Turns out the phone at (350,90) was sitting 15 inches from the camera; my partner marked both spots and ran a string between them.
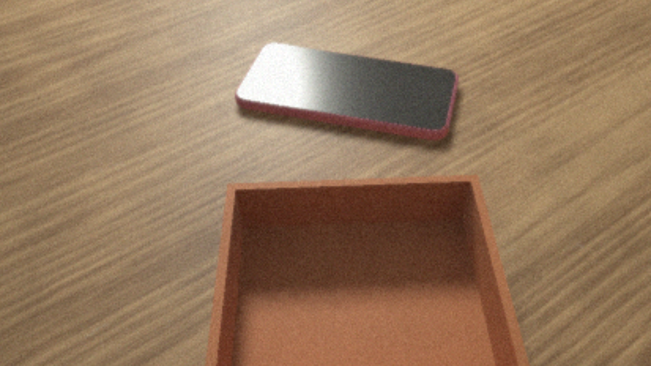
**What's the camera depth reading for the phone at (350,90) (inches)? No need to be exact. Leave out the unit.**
15

